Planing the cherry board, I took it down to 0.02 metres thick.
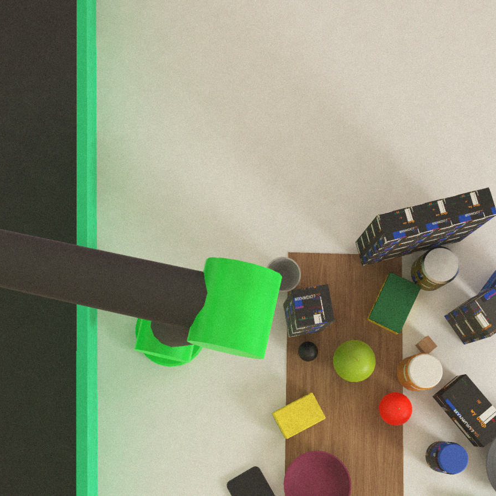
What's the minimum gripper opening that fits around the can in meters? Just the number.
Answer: 0.07
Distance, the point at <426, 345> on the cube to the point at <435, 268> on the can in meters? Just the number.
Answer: 0.16
